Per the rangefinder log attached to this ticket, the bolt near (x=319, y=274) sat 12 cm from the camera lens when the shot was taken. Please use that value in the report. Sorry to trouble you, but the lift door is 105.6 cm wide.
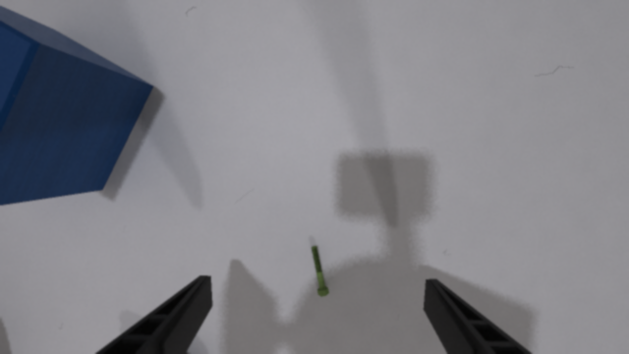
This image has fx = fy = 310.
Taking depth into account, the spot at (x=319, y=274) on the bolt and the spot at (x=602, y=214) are 10.6 cm apart.
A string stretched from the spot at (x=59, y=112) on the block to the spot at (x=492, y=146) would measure 14.1 cm.
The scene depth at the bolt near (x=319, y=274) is 12 cm.
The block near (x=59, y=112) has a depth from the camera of 8.9 cm.
